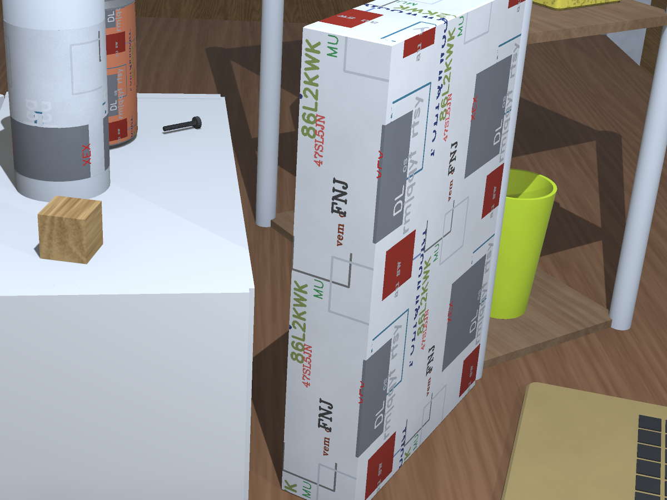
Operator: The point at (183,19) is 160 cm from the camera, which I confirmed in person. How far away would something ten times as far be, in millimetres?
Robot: It works out to 16000 mm.
